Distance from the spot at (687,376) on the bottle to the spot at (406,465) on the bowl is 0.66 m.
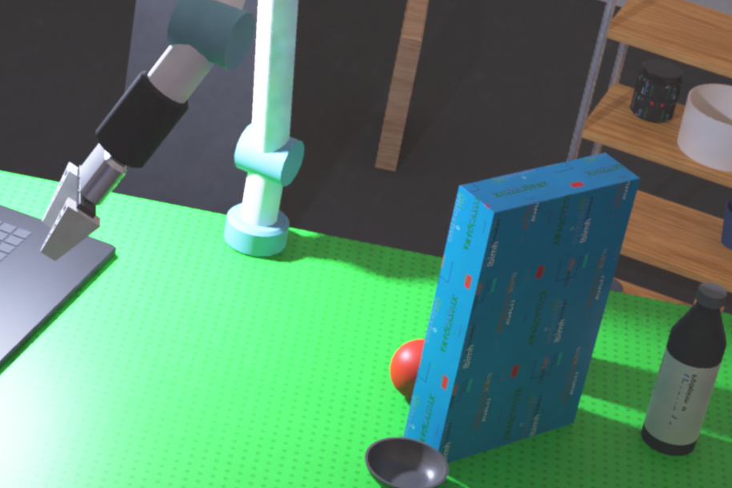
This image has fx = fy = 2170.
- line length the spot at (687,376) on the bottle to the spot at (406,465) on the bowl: 0.66 m
